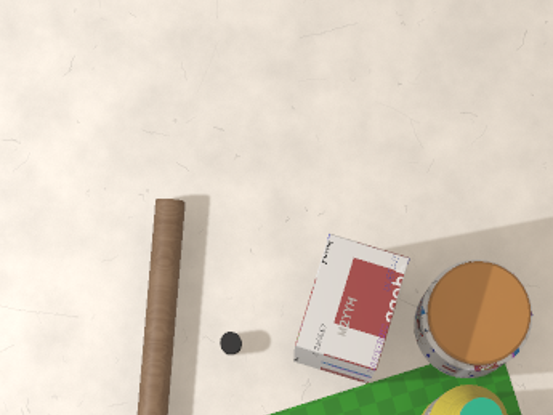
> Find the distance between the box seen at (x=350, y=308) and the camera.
147 cm
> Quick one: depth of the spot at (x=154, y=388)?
159 cm
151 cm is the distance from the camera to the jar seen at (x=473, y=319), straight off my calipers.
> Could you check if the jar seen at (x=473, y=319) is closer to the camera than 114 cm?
no
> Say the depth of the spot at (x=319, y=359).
152 cm
